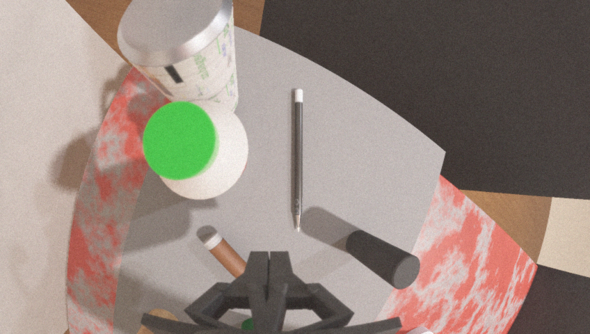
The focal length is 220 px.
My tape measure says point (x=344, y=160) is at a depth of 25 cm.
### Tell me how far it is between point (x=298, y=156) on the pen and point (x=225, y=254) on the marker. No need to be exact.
13 cm

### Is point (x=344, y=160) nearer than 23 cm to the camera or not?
no

